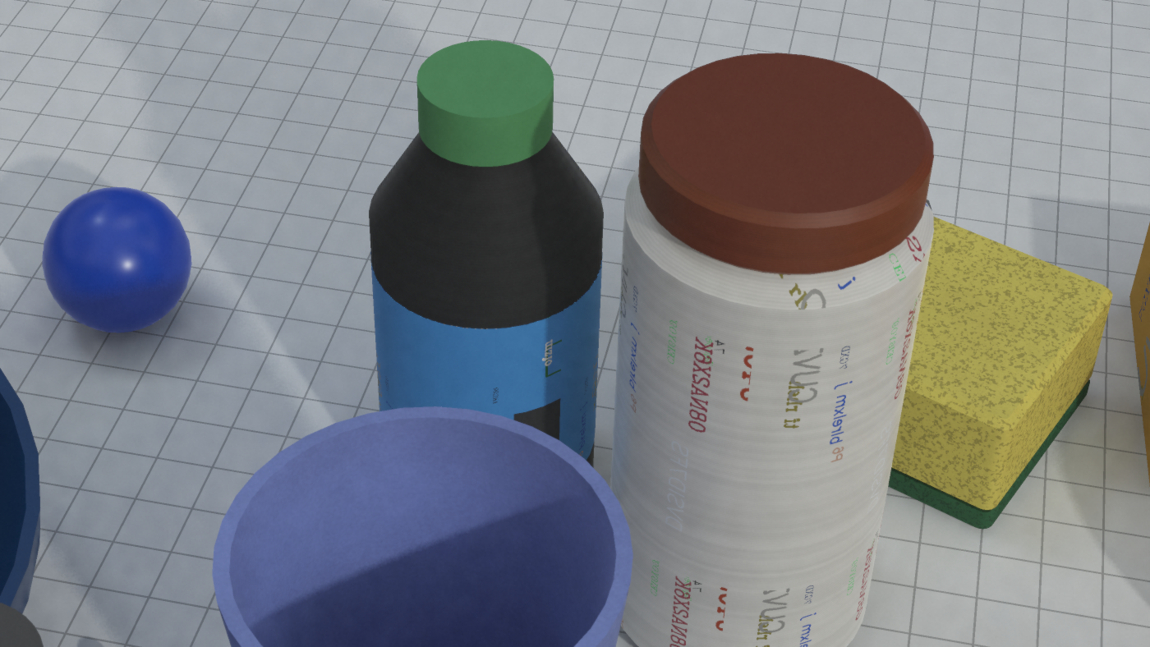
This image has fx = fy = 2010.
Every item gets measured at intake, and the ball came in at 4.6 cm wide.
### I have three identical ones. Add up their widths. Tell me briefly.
Going by the figure you gave, it's 13.8 cm.

